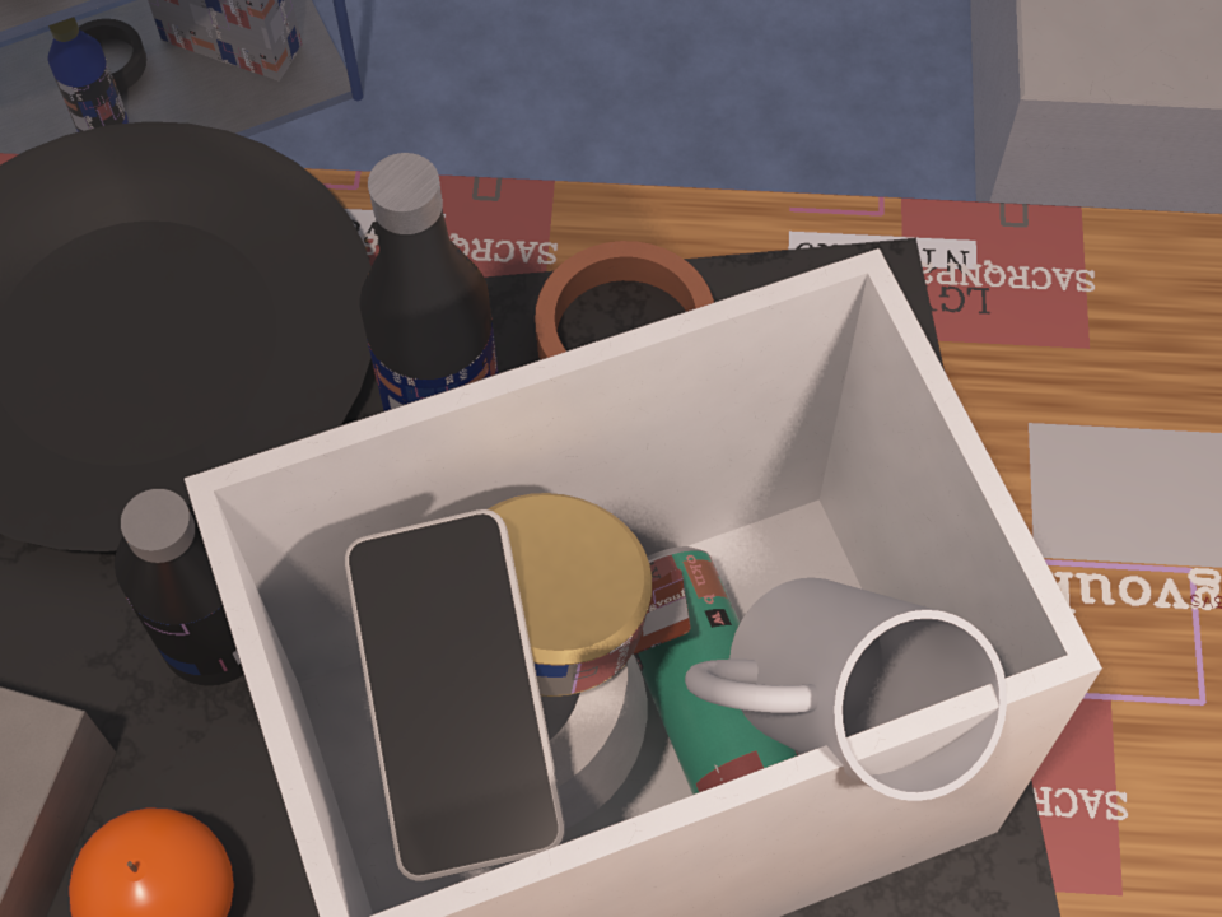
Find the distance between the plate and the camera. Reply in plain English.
1.027 m, roughly.
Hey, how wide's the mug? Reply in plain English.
0.061 m or so.
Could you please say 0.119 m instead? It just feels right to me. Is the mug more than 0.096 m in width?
no
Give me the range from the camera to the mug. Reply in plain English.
Maybe 0.784 m.
